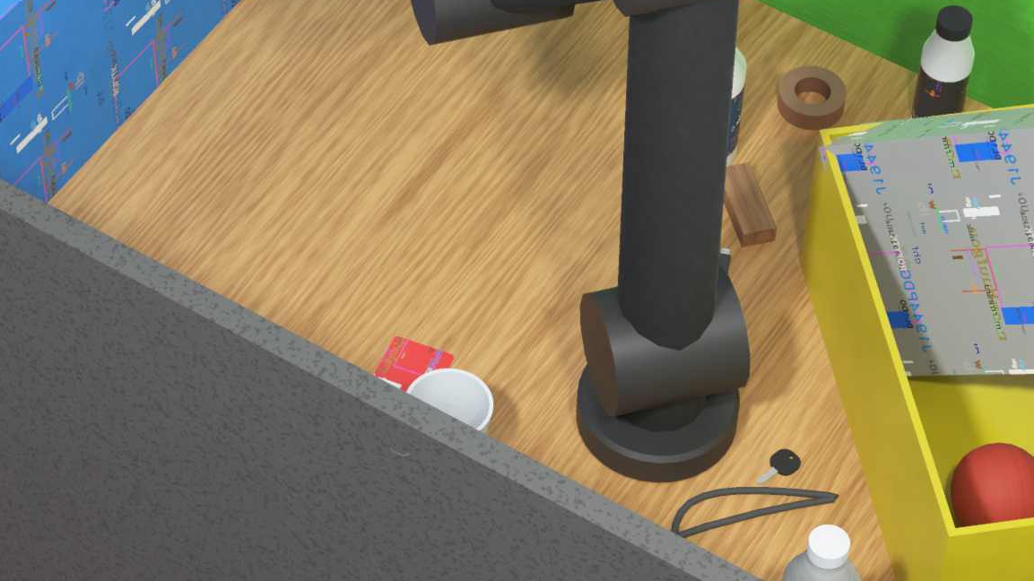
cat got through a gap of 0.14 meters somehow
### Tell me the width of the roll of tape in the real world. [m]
0.06

